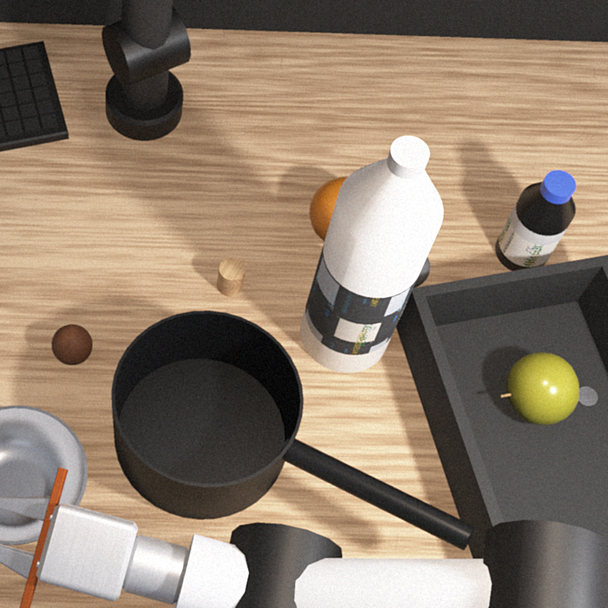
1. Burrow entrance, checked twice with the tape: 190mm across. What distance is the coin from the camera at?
I'd estimate 1197mm.
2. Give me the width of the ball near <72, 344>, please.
Somewhere near 39mm.
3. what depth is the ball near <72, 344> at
It's about 1171mm away.
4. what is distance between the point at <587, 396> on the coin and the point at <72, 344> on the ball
The distance is about 502mm.
